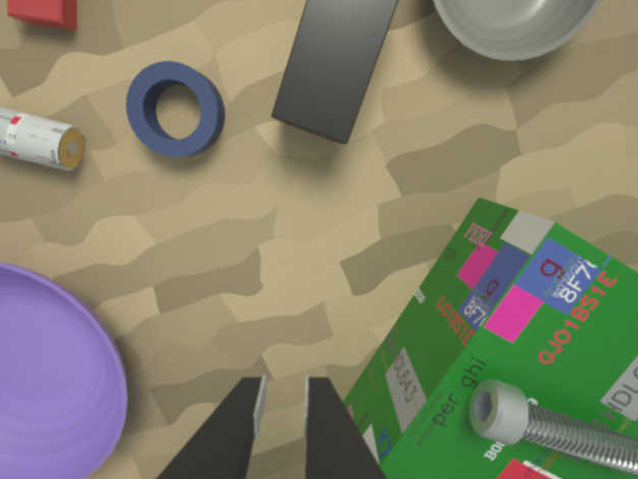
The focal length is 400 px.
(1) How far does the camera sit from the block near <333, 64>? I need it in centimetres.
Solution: 18.9
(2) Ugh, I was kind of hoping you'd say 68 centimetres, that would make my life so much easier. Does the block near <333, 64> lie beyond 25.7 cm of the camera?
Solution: no
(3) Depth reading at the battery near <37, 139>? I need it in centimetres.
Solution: 21.9
